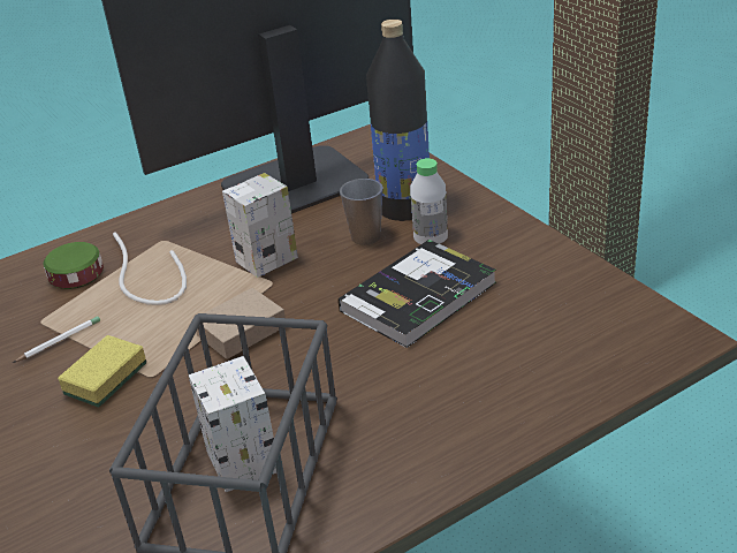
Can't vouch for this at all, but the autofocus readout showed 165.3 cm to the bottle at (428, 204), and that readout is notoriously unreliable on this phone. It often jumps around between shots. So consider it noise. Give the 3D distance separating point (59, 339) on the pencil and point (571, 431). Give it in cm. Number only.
71.3

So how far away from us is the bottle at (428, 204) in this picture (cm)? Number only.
148.6

